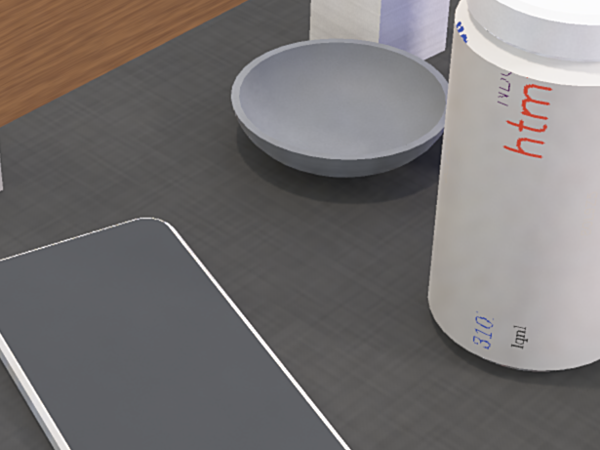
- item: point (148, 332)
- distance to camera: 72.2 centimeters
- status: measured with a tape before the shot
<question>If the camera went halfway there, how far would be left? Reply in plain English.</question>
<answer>That comes to 36.1 centimeters.</answer>
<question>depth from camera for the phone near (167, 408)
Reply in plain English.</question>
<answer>The camera is 68.4 centimeters from the phone near (167, 408).</answer>
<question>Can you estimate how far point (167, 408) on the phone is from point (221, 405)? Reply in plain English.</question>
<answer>I get 2.3 centimeters.</answer>
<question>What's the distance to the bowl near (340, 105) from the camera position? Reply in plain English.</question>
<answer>It's 88.3 centimeters away.</answer>
